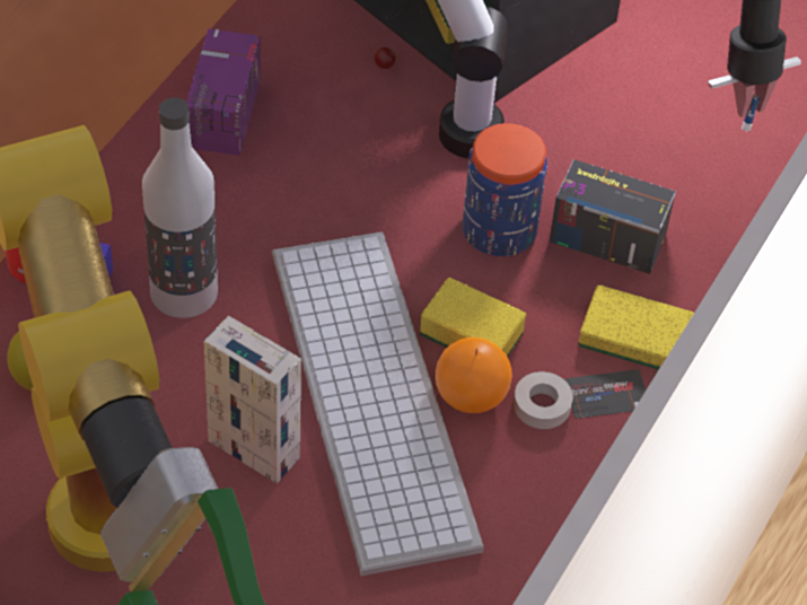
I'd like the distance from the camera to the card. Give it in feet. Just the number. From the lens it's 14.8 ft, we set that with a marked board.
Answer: 14.8
